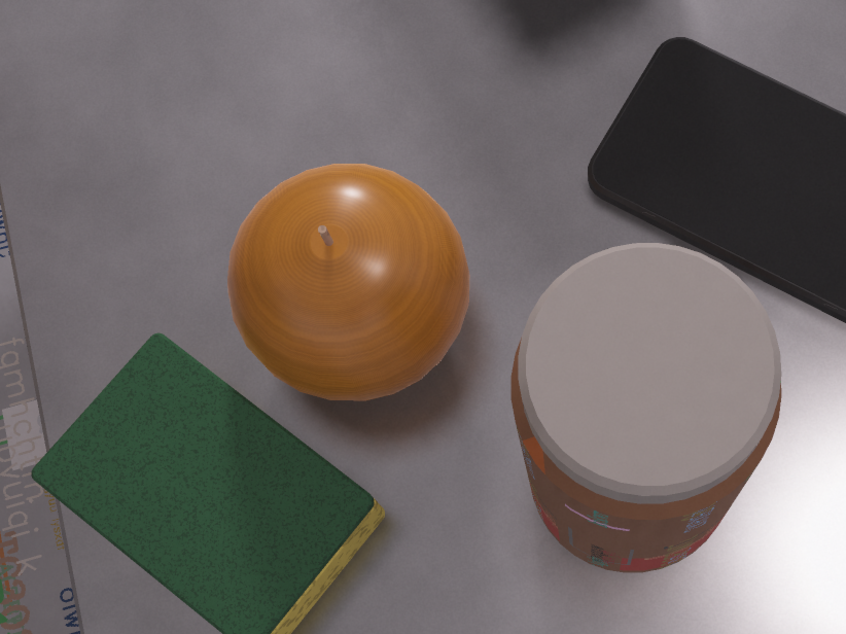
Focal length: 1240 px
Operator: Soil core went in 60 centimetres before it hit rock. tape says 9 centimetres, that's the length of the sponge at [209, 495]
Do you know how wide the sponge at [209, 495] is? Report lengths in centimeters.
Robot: 6
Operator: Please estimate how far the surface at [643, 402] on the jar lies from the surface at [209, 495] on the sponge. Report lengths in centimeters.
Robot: 16
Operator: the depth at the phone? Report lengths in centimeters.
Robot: 41
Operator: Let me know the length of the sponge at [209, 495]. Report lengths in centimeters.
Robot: 9
